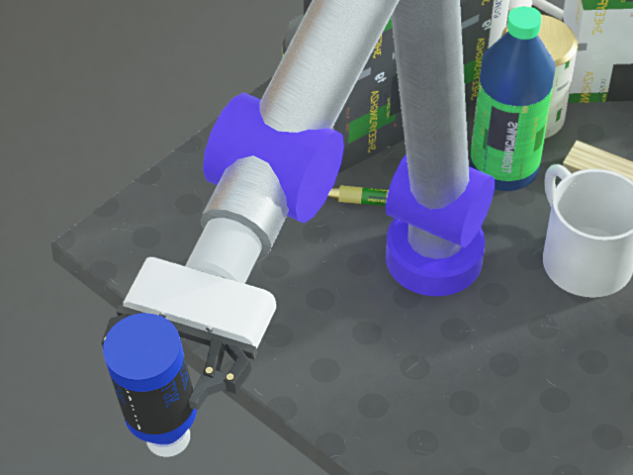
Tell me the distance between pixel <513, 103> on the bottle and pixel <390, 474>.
About 0.37m

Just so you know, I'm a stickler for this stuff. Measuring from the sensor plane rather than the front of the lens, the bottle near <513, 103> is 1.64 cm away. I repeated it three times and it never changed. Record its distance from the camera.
1.64 cm can't be right. It looks like about 1.64m.

